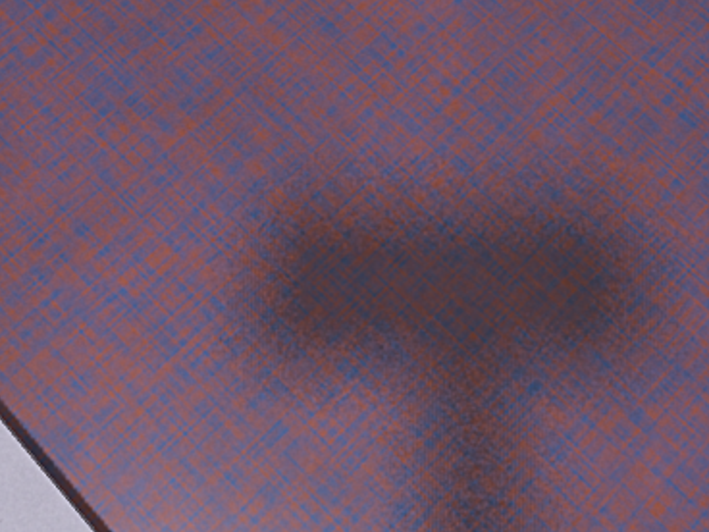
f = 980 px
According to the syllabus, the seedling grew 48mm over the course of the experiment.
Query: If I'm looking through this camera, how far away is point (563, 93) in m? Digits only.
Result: 0.251
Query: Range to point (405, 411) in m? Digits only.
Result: 0.22
